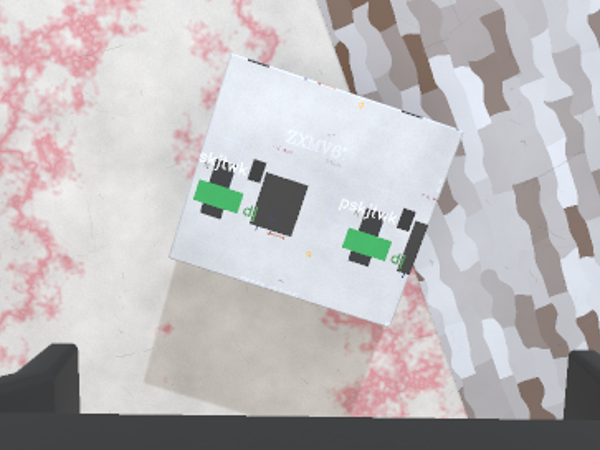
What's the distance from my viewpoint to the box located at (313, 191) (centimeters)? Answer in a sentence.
The distance between the lens and the box located at (313, 191) is 34.5 centimeters.
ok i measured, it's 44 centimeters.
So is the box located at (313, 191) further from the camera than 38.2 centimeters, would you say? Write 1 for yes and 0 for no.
1
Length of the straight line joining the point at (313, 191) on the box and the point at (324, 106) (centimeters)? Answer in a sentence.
A straight line from the point at (313, 191) on the box to the point at (324, 106) would be 5.6 centimeters long.
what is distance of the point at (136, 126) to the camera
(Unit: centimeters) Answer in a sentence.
The distance between the lens and the point at (136, 126) is 49.8 centimeters.
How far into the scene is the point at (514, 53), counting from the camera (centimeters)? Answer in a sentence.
In camera coordinates, the point at (514, 53) has a depth of 49.1 centimeters.
